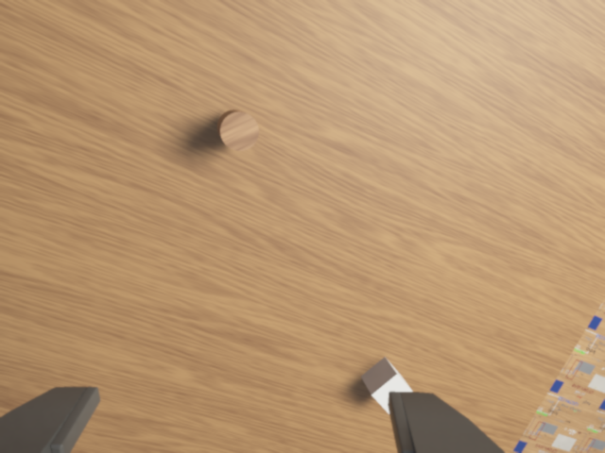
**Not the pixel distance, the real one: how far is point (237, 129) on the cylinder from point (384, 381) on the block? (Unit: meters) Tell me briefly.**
Point (237, 129) on the cylinder and point (384, 381) on the block are 0.21 m apart.

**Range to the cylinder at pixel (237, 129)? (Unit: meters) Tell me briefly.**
The distance from the camera to the cylinder at pixel (237, 129) is 0.265 m.

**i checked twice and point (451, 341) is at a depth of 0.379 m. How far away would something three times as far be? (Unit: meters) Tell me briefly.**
Going by the figure you gave, it's 1.137 m.

